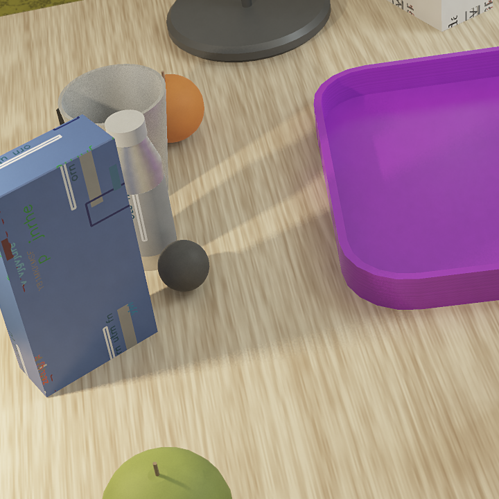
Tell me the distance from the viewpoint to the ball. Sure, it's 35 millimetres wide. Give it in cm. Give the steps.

Actual size ≈ 3.5 cm (given)
Edge pixels: (157, 265), (208, 265)
Apparent size = 208 - 157 = 51 px
Focal length ≈ 1230 px
Depth = focal length · actual size / apparent size = 1230 · 3.5 / 51 = 84.4 cm
